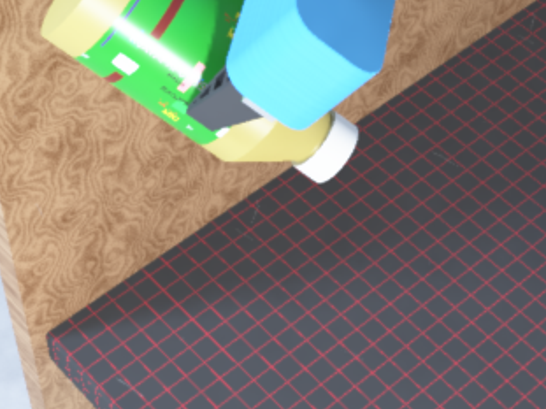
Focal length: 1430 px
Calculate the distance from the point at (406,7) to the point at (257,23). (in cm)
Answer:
about 39.3cm
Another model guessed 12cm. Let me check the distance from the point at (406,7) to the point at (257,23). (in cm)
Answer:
about 39.3cm
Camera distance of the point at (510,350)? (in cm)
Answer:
about 83.9cm
